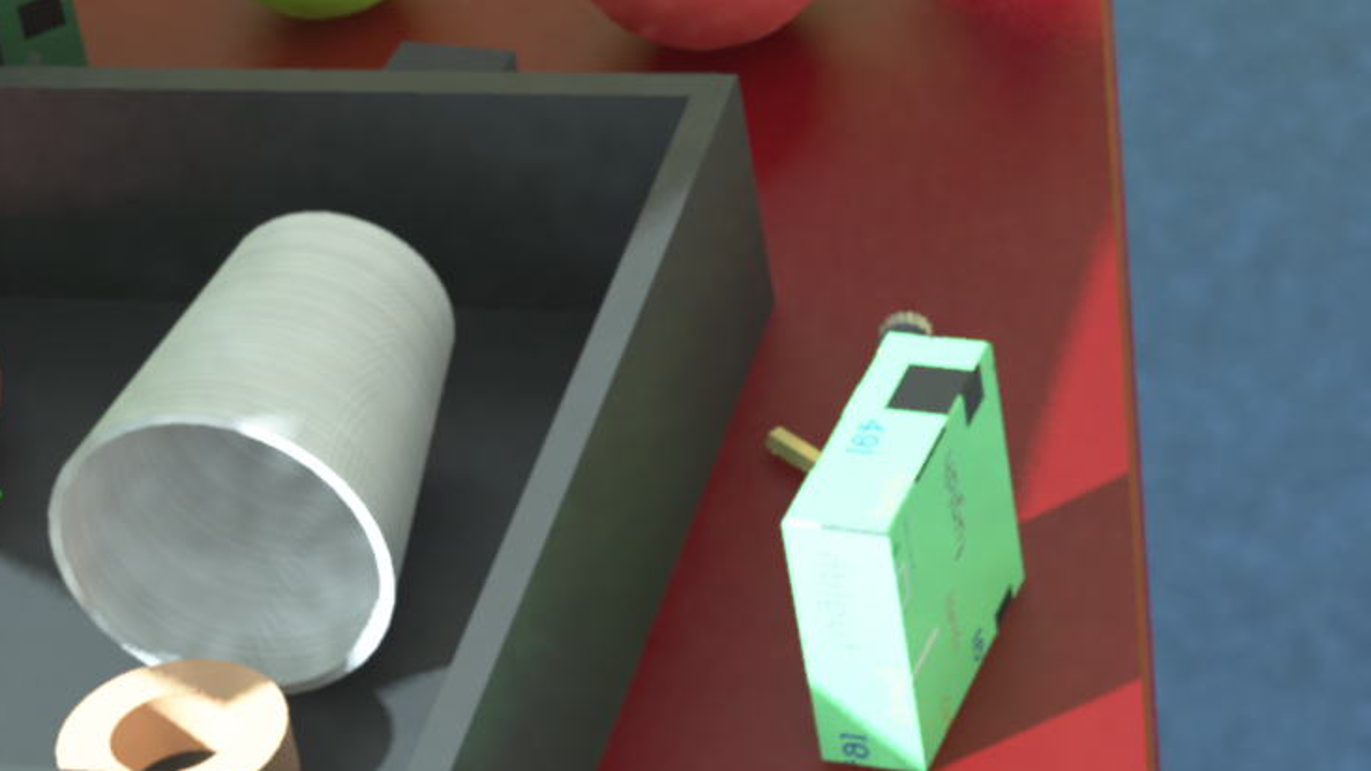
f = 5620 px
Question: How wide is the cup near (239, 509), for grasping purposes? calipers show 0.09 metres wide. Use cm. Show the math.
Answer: Physical size: about 9.0 cm, as given
So the width is 9.0 cm.
